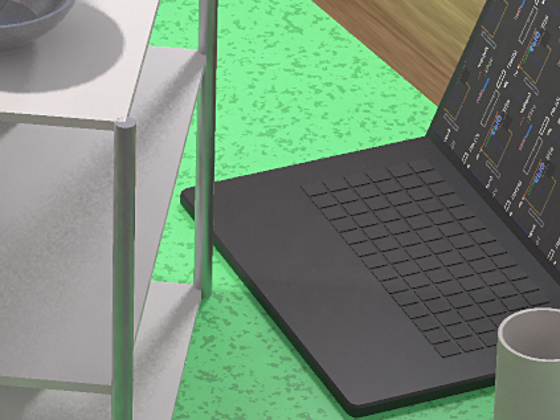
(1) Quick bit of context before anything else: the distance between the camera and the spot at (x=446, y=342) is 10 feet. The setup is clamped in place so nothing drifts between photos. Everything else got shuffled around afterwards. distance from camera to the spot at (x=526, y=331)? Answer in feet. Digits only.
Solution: 9.8
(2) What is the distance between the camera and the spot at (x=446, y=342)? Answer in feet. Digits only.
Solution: 10
